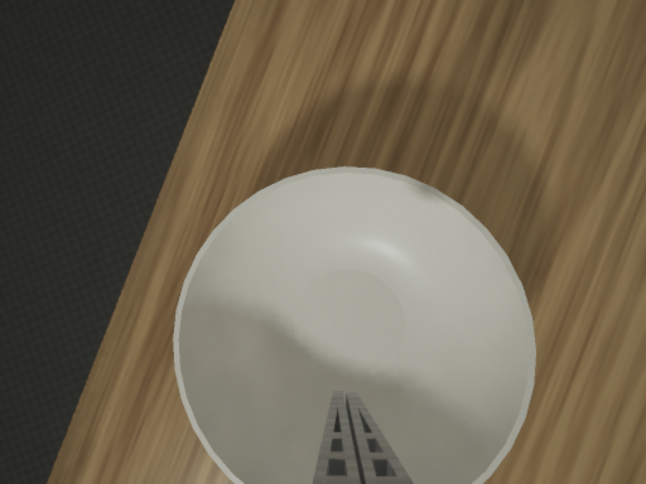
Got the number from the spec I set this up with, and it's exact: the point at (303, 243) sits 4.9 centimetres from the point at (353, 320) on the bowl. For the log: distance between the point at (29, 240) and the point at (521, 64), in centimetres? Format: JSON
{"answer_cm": 124.4}

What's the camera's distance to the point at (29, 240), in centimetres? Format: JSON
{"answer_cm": 99.8}

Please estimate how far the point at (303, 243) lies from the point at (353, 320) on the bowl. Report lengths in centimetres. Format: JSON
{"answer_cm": 4.9}

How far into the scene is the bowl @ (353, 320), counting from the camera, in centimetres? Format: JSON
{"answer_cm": 18.7}

